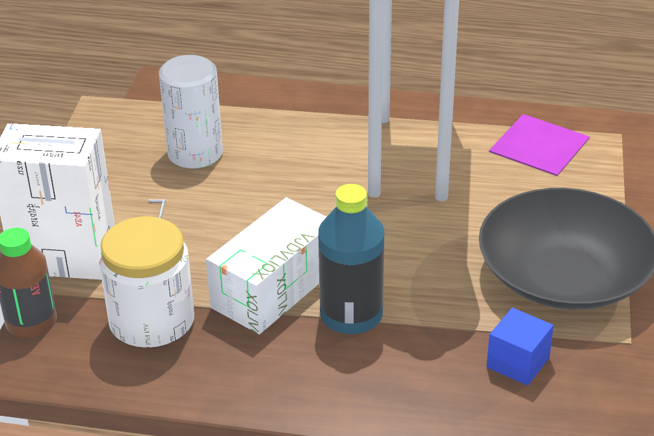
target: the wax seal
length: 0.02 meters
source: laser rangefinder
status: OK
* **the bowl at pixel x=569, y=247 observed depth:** 1.49 meters
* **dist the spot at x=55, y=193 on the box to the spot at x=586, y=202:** 0.58 meters
